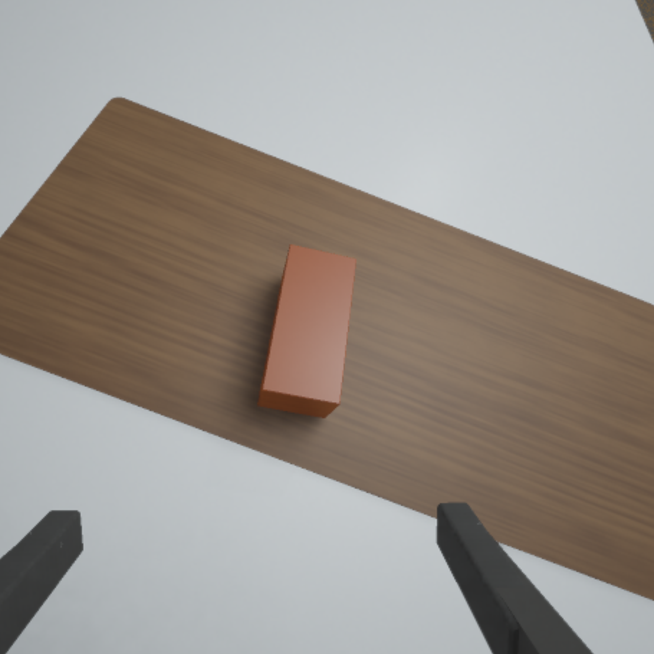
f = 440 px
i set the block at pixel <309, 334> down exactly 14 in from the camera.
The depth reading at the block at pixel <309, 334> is 14 in.
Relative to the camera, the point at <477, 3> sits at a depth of 27.4 in.
